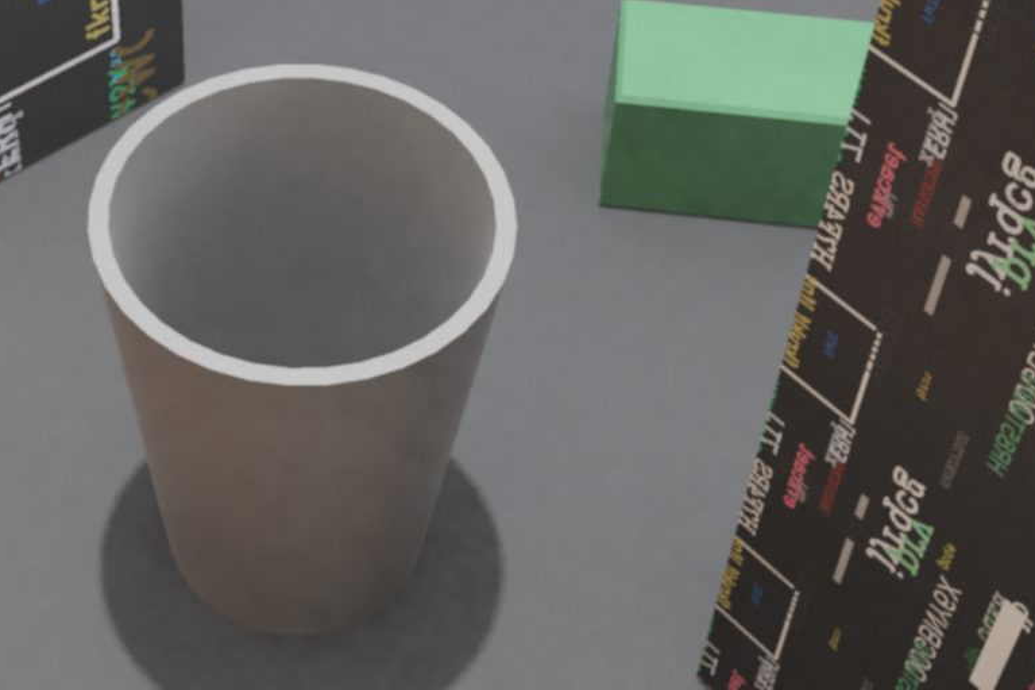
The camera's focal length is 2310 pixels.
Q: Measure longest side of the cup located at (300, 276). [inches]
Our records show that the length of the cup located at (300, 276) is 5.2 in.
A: 5.2 in
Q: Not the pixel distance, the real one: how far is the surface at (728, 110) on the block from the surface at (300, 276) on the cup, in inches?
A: approx. 5.3 in
